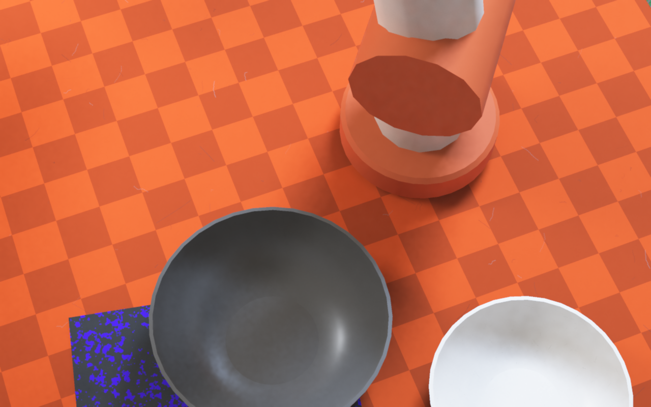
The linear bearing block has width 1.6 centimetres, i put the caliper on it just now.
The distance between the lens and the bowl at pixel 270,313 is 100 centimetres.
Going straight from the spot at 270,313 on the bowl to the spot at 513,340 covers 20 centimetres.
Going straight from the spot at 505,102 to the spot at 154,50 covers 33 centimetres.
